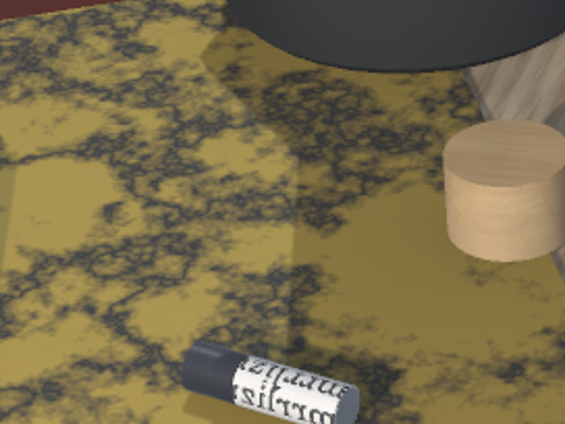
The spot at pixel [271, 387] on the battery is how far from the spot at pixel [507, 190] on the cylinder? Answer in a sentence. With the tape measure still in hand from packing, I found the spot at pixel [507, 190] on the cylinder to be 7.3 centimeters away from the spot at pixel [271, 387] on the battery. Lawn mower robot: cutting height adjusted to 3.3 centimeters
You said it's 7.3 centimeters.
